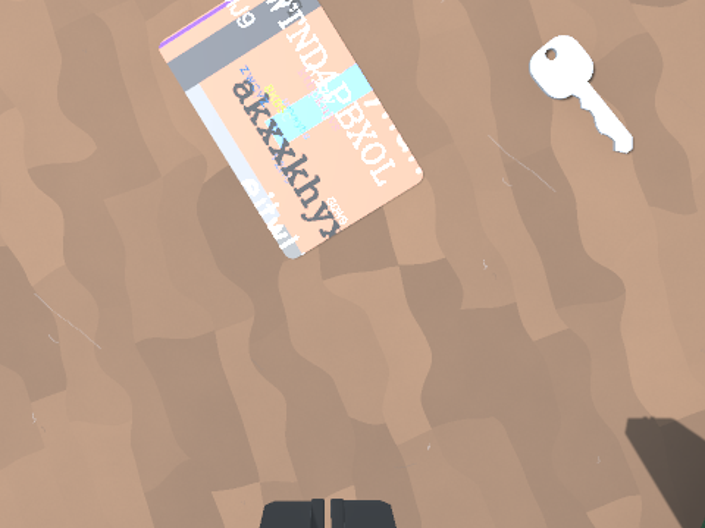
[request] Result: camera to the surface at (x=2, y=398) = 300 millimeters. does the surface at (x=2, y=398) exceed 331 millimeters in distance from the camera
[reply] No.
